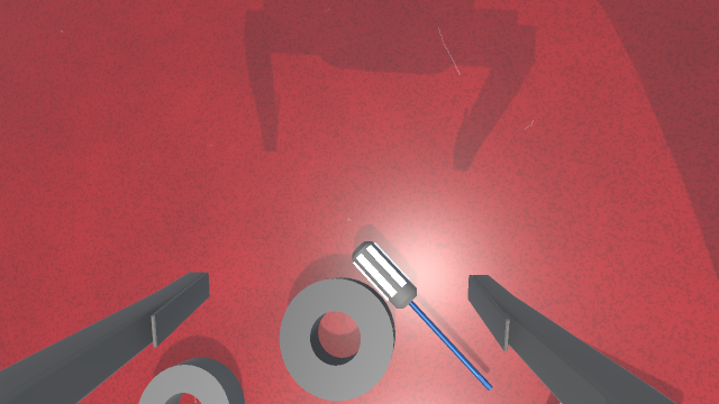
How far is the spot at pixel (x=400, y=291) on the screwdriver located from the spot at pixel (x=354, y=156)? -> 10 cm.
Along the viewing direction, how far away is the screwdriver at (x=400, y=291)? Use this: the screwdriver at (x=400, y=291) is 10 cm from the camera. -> 10 cm.
